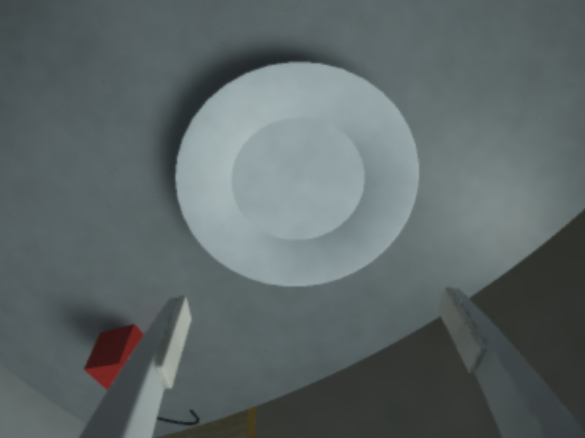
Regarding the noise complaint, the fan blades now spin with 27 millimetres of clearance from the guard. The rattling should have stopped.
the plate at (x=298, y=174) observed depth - 213 millimetres.
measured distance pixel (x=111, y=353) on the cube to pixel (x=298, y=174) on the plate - 220 millimetres.
